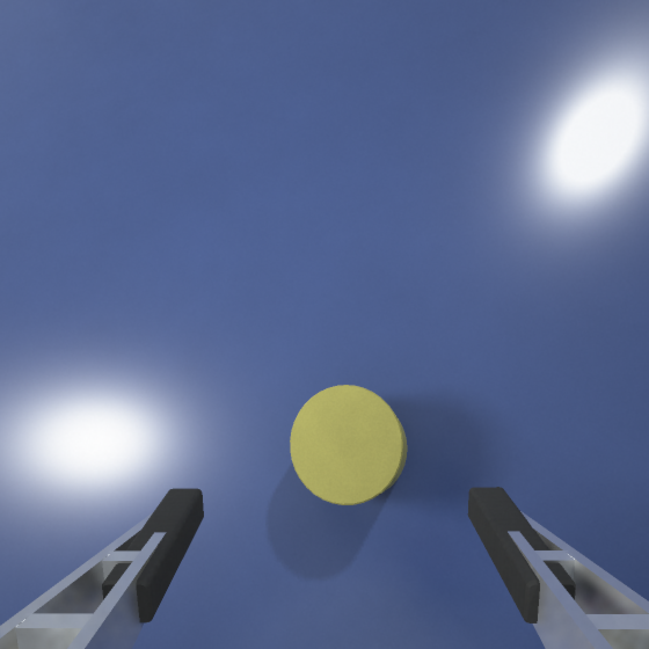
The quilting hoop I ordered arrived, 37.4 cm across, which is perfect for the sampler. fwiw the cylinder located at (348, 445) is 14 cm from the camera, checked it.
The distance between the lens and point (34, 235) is 26.6 cm.
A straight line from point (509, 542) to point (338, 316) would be 12.7 cm long.
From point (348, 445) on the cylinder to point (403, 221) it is 11.8 cm.
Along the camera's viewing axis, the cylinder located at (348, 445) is 14 cm out.
